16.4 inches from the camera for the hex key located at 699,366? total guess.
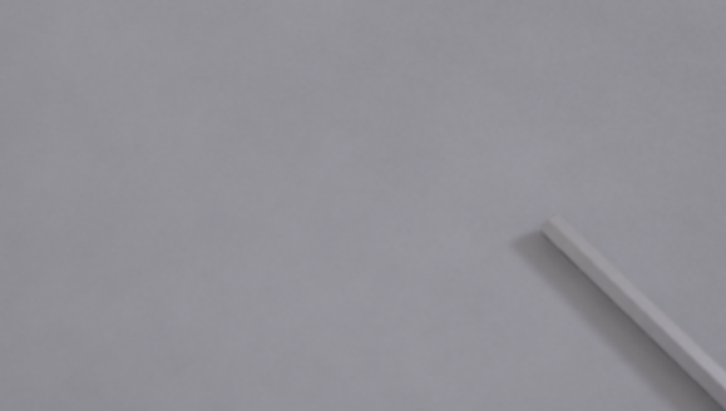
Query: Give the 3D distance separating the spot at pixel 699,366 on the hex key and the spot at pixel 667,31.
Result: 3.3 inches
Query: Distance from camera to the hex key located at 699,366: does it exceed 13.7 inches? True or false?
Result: false
